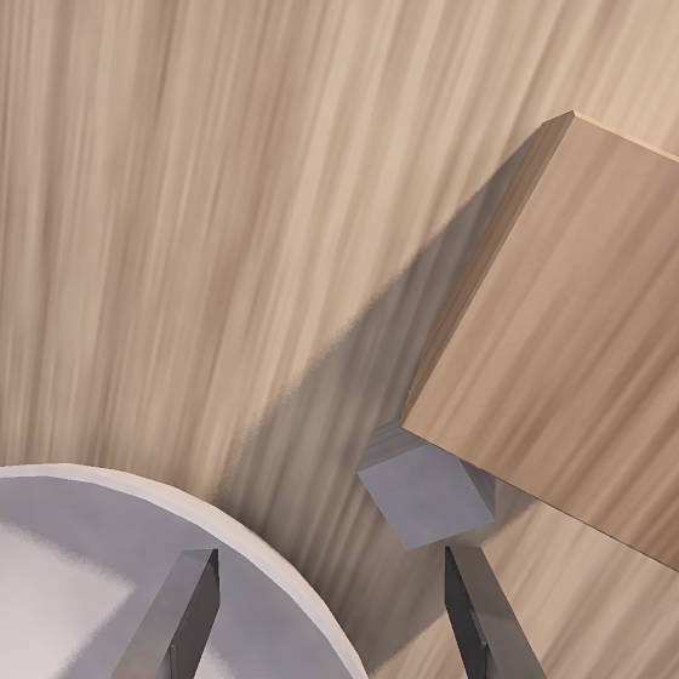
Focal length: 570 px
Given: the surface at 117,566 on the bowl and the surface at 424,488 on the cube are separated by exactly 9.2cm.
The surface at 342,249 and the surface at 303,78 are 3cm apart.
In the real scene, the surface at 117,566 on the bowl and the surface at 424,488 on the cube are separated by 9.2cm, point to point.
